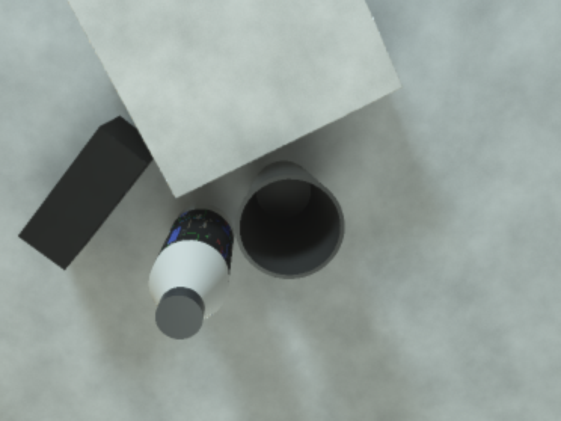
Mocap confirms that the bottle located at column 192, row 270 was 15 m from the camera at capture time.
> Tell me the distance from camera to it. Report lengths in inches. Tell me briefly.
That 15 m doesn't fit this picture. I'd estimate 15 inches.
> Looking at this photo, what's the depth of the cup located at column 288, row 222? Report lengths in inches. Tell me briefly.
Its depth is about 20 inches.
